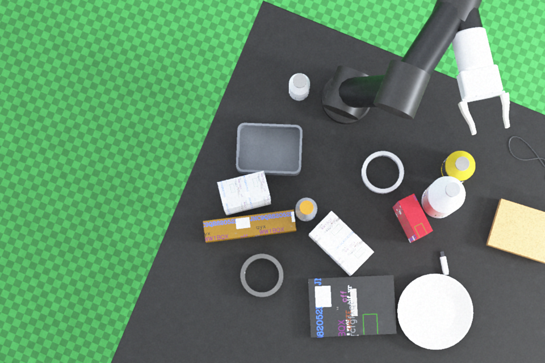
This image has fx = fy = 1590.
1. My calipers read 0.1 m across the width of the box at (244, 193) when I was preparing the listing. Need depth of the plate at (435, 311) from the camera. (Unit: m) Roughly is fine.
3.5 m
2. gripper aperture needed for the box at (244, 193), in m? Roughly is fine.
0.1 m
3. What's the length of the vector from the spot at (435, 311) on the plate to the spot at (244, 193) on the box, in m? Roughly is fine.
0.5 m
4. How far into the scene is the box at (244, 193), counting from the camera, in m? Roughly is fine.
3.3 m
